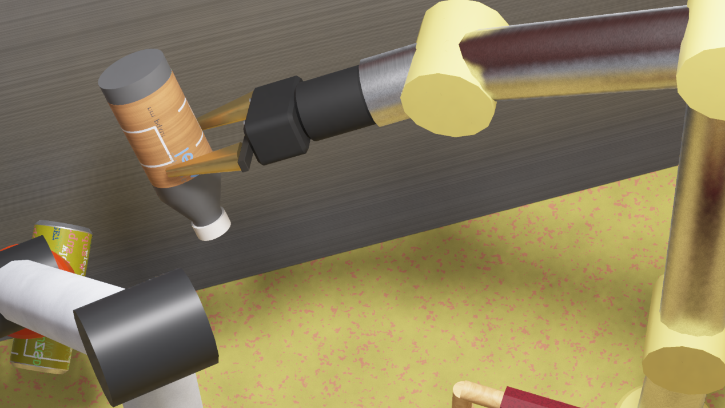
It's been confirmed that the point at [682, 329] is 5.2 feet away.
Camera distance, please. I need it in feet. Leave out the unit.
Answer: 5.2
